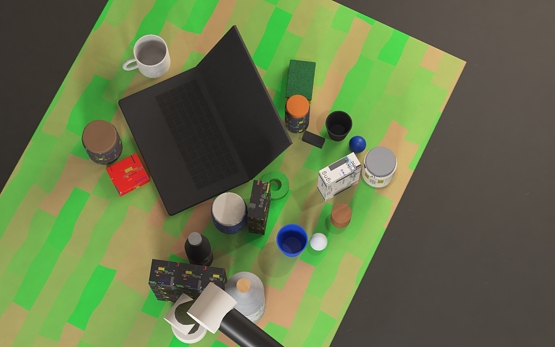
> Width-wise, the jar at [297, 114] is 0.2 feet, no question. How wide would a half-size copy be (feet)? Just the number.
0.1
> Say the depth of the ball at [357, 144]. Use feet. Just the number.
11.3
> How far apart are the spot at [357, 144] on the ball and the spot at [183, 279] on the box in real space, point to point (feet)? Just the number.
2
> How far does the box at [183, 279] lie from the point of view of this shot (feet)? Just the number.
10.3
